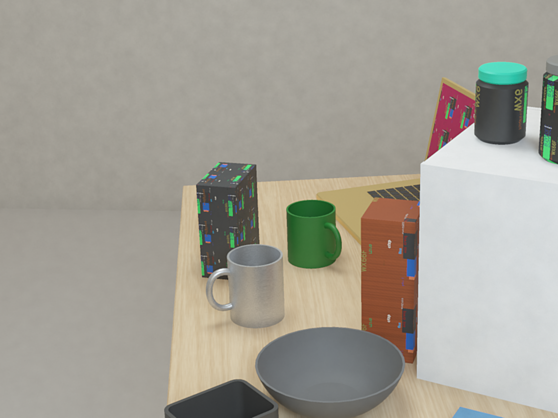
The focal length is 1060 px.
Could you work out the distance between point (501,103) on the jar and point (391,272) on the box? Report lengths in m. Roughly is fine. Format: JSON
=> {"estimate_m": 0.3}
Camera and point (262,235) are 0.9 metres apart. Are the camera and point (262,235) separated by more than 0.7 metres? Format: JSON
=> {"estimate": true}
